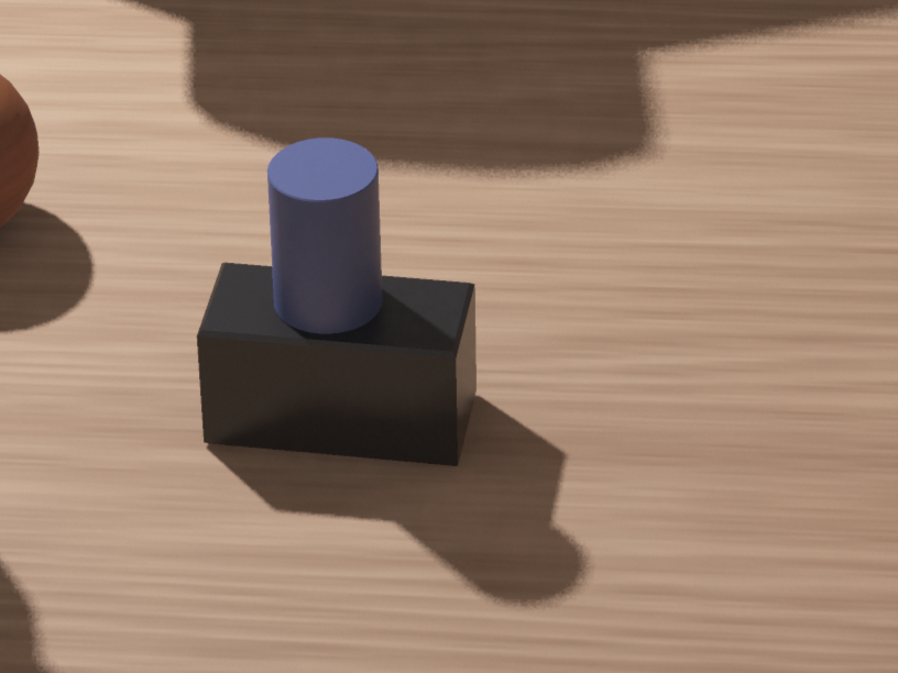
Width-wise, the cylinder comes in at 29 mm.
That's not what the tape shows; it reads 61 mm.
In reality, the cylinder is 61 mm wide.
